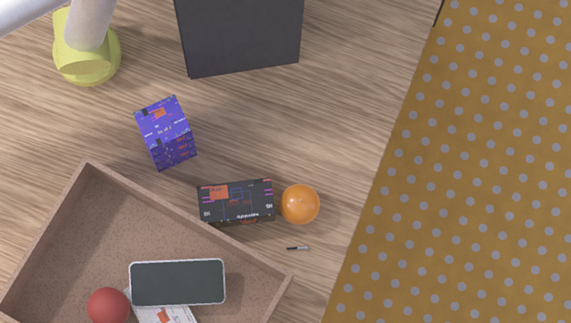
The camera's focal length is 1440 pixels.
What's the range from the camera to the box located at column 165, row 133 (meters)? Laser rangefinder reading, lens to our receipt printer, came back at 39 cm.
2.32m from the camera.
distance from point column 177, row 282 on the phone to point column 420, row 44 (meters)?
Close to 0.61m.
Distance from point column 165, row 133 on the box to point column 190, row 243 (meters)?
Approximately 0.25m.
